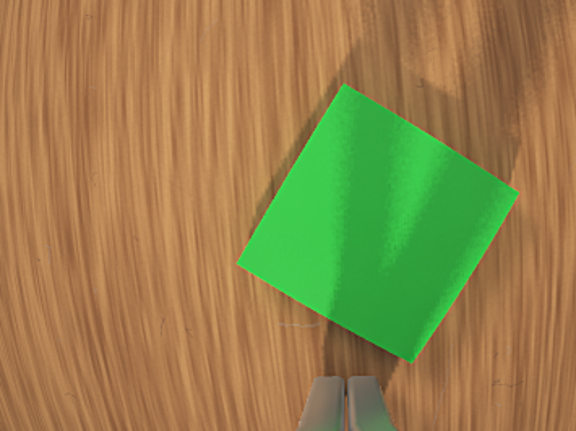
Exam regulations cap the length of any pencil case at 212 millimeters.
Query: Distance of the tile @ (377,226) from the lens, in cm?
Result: 9.4 cm
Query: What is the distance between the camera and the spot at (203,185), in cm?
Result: 10.7 cm
